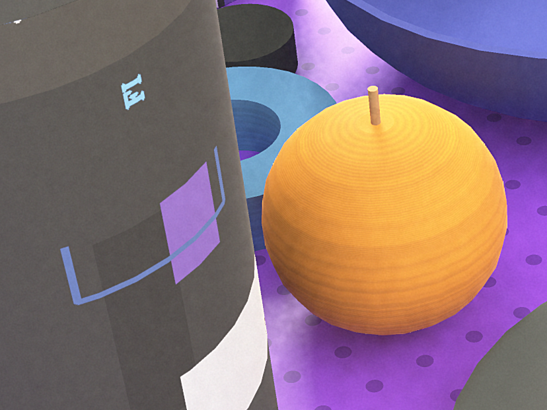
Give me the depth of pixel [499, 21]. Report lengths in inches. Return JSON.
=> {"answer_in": 20.9}
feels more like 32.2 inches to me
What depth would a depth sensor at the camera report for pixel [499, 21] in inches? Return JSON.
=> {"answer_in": 20.9}
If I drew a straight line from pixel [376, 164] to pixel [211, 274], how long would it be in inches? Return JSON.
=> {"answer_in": 3.1}
